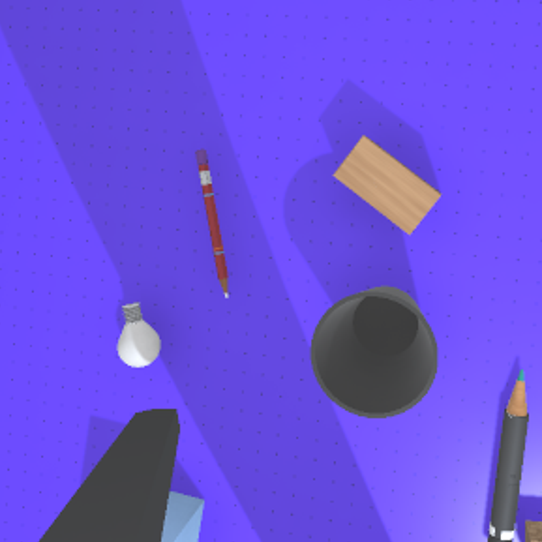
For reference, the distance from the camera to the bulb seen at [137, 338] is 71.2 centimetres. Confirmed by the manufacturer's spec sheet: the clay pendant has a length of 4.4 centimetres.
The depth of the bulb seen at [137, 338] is 71.2 centimetres.
